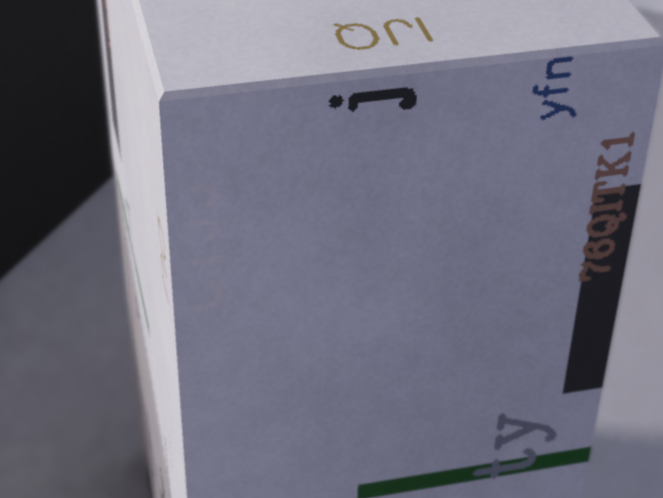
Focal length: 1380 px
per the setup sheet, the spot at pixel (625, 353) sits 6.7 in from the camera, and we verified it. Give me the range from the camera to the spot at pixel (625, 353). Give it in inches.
6.7 in
